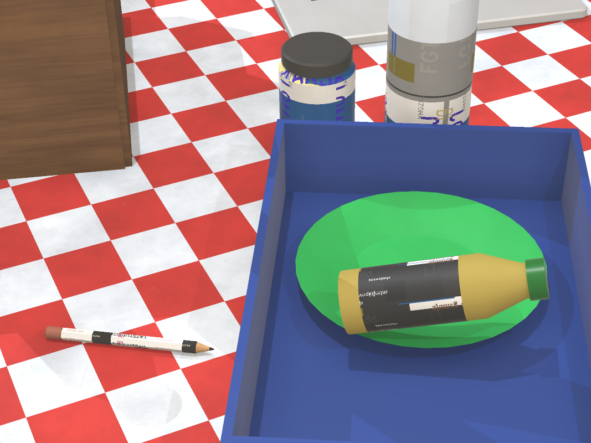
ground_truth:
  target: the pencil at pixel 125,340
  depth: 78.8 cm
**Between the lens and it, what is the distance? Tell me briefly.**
78.8 cm.

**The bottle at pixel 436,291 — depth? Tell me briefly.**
Depth: 73 cm.

